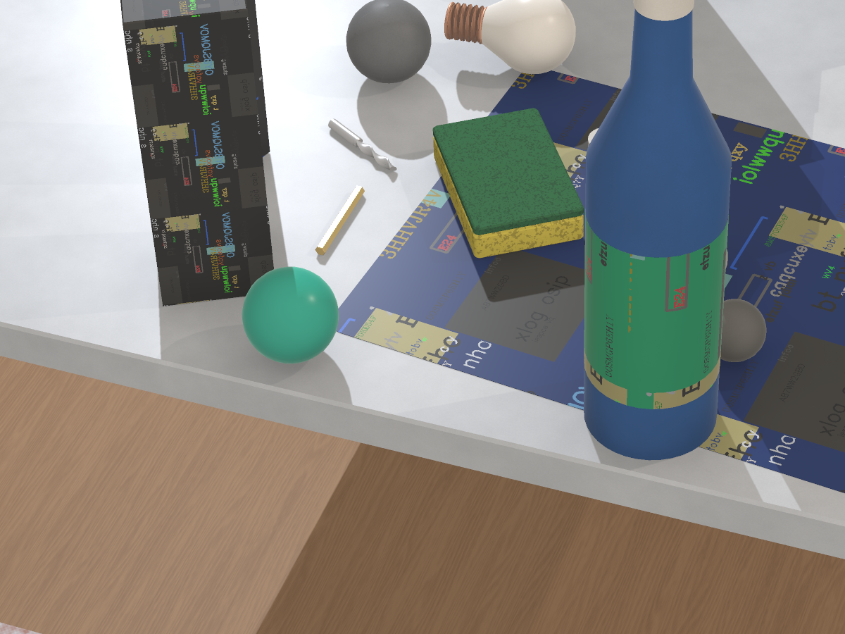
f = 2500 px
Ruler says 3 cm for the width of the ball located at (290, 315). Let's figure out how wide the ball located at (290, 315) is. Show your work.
Physical size ≈ 3.0 cm (as stated)
There's nothing to calculate: the width is 3.0 cm.
